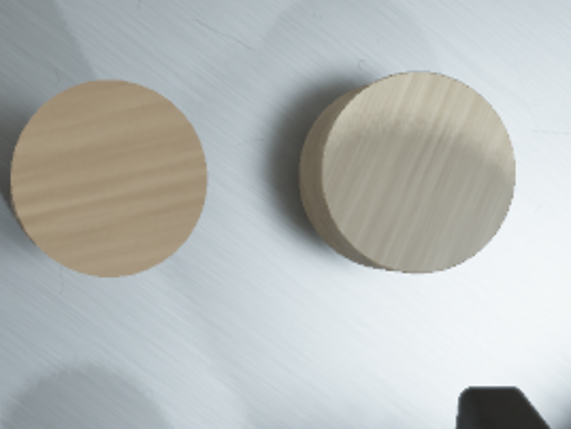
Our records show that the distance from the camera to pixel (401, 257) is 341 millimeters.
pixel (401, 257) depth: 341 millimeters
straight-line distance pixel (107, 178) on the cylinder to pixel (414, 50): 152 millimeters
